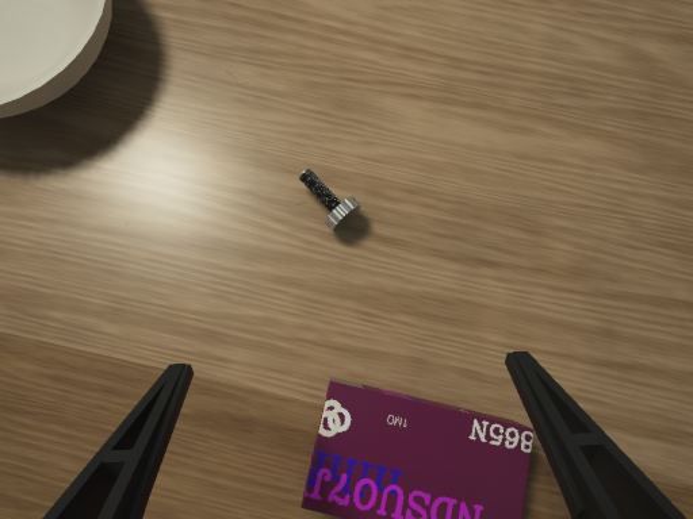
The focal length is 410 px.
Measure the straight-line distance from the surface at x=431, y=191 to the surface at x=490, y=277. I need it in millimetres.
55 mm
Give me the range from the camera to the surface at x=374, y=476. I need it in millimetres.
166 mm
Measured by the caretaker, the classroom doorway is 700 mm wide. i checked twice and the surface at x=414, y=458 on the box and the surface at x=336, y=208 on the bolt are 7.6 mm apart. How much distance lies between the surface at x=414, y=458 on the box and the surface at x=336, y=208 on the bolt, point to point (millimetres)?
That 7.6 mm doesn't fit this picture. I'd estimate 115 mm.
